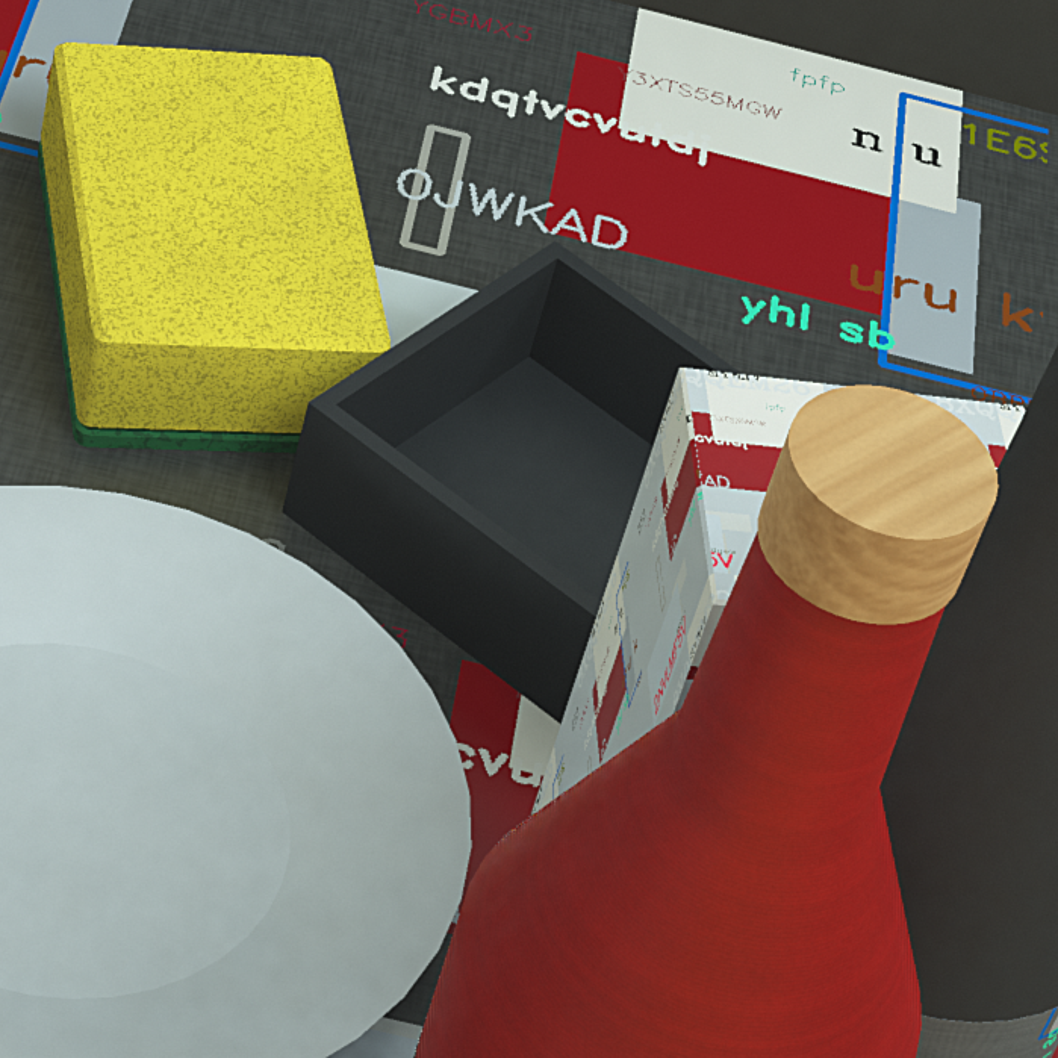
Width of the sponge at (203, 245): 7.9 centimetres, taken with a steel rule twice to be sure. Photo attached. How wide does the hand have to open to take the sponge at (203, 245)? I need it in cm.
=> Based on your figure, 7.9 centimetres.
